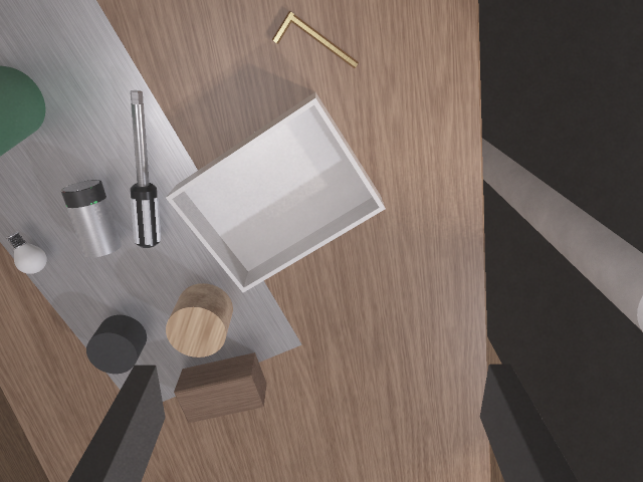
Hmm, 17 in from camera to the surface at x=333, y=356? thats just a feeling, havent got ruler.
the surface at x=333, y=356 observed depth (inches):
20.8
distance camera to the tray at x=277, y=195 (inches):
17.8
